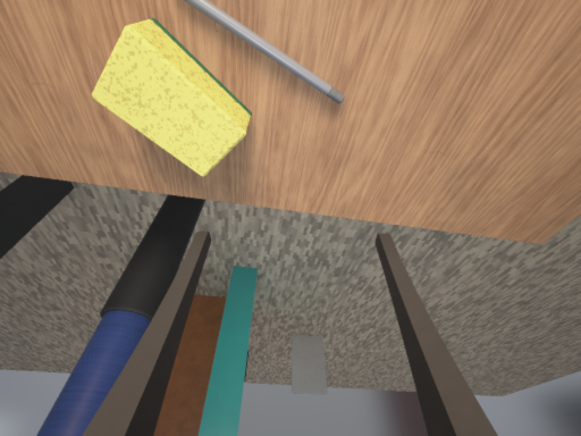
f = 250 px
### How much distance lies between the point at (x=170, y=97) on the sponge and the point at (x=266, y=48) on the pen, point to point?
72 mm

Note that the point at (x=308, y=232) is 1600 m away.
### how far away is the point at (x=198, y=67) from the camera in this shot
177 mm

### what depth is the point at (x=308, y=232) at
It looks closer to 1562 mm, so I'd double-check that 1600 m.

